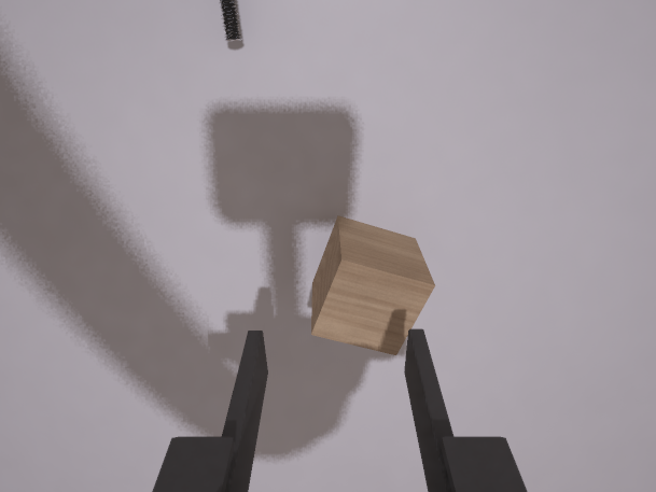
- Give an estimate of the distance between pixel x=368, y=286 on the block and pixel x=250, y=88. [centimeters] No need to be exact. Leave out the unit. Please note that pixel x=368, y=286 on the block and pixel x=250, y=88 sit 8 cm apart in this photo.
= 8
